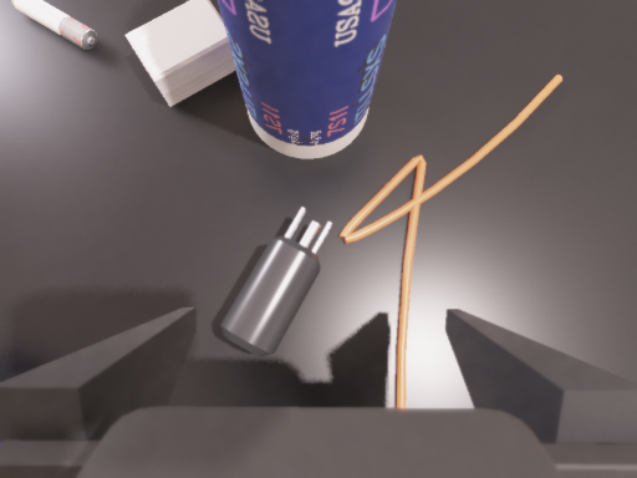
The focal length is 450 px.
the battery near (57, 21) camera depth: 22.2 cm.
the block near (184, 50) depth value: 20.3 cm.
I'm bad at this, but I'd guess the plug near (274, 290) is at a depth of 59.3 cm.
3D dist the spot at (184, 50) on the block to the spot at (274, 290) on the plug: 11.7 cm.
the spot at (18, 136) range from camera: 22 cm.
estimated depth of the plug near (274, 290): 17.3 cm.
